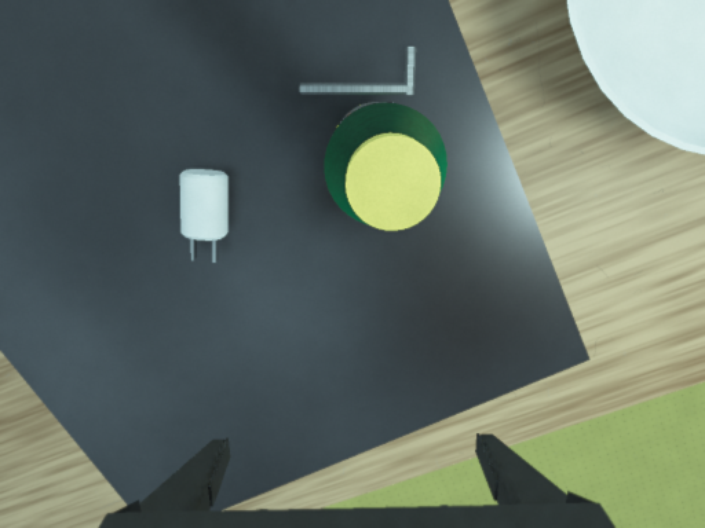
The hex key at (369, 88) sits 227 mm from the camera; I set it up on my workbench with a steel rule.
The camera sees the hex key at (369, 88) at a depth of 227 mm.
